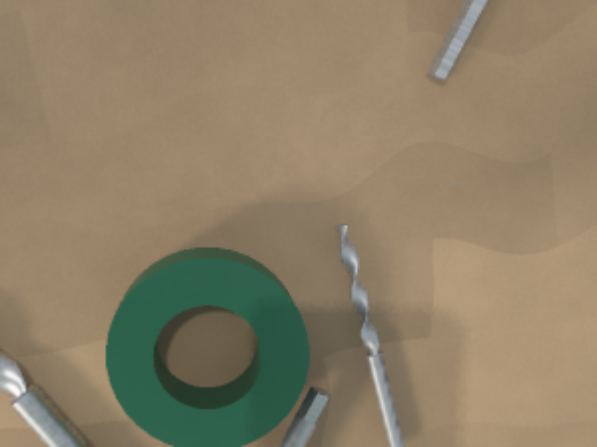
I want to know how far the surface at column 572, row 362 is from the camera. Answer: 244 mm
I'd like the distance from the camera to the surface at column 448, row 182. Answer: 231 mm
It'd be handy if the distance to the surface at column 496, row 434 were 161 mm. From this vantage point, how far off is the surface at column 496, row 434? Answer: 244 mm
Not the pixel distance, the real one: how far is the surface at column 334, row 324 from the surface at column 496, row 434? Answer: 67 mm
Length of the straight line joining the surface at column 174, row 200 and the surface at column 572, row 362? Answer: 137 mm
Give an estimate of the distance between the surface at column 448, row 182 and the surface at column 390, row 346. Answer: 53 mm
